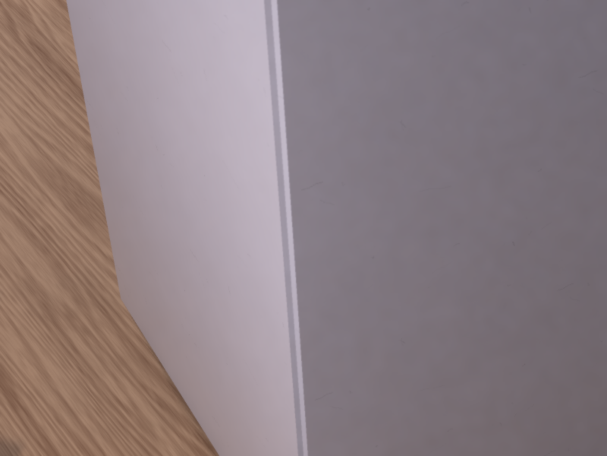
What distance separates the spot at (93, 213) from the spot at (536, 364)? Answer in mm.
They're about 457 millimetres apart.

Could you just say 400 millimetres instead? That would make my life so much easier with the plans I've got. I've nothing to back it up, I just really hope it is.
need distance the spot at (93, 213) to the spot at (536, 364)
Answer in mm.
It's about 457 millimetres.

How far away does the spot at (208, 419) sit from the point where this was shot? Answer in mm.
The depth is 1132 millimetres.

